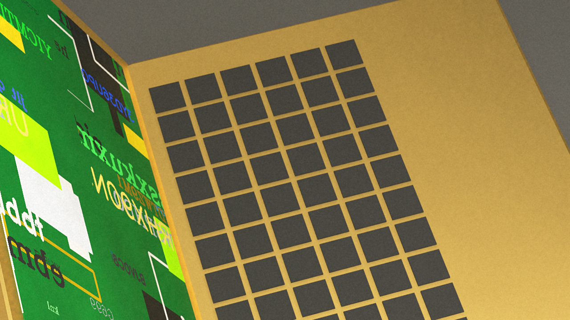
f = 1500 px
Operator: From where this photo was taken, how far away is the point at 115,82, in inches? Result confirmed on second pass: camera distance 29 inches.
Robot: The camera is 29 inches from the point at 115,82.
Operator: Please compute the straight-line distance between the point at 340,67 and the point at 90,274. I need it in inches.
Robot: Straight line: 9 inches.
